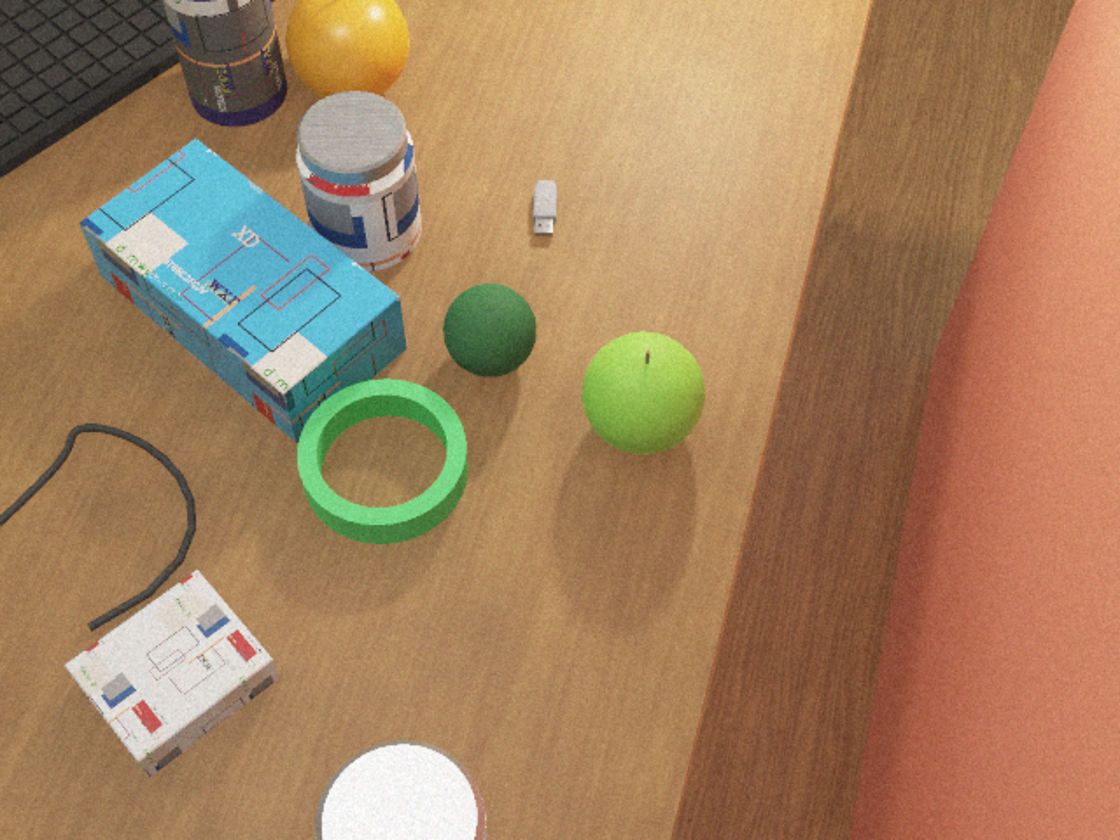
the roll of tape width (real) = 0.1 m.
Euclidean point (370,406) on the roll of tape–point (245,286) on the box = 0.1 m.
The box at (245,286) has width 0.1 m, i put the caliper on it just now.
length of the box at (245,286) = 0.18 m.
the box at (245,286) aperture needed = 0.1 m.
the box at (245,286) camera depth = 0.86 m.
